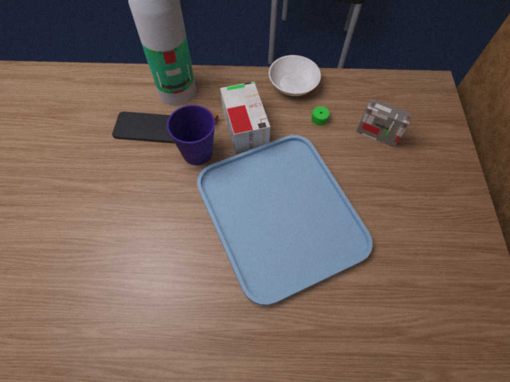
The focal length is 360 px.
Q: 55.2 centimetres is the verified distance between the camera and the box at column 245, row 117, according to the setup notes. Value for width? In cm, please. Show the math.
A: Depth ~ 55.2 cm (from the question)
Opposite edges: (226, 121), (264, 110)
Apparent span = sqrt((264 - 226)**2 + (121 - 110)**2) = 40 px
True span = depth * apparent span / focal length = 55.2 * 40 / 360 = 6.1 cm
